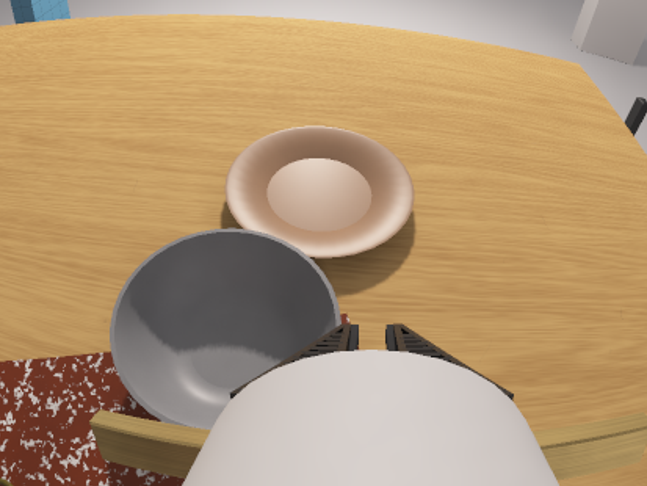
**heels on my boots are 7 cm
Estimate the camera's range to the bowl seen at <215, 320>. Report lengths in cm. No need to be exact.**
29

